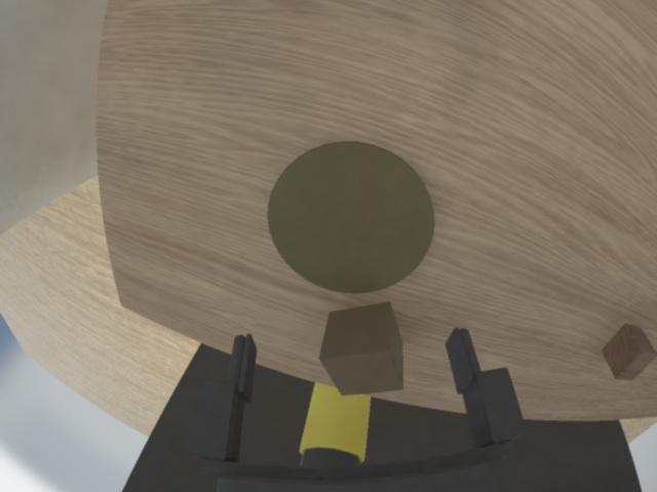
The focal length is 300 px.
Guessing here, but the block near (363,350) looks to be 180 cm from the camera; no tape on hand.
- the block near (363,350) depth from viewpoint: 18 cm
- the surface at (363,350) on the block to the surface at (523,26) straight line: 21 cm
